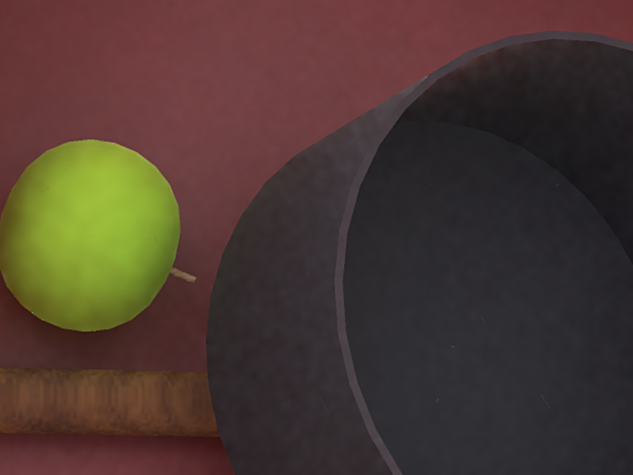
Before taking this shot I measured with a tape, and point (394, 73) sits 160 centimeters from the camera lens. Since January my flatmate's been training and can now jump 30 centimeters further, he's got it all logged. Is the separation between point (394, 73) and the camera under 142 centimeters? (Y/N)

N

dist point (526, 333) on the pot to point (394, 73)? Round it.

16 centimeters

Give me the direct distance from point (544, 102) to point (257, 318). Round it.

19 centimeters

